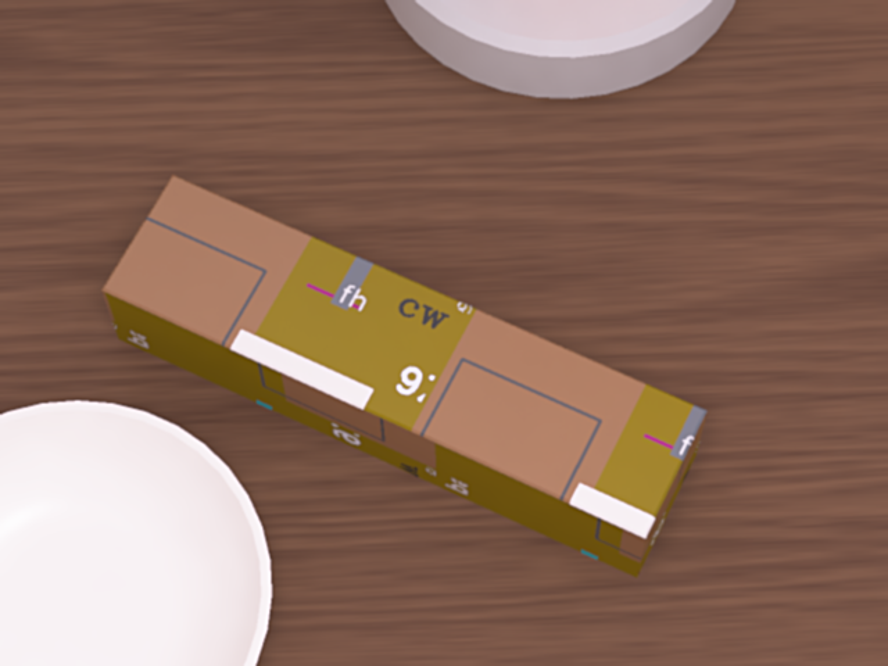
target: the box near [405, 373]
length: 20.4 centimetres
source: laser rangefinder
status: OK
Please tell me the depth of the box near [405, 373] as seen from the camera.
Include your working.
Physical size = 20.4 cm (your figure)
Opposite edges: (129, 245), (676, 496)
Apparent size = sqrt((676 - 129)^2 + (496 - 245)^2) = 602 px
Focal length: about 2240 px
Depth = focal length * physical size / apparent size = 2240 * 20.4 / 602 = 75.9 cm
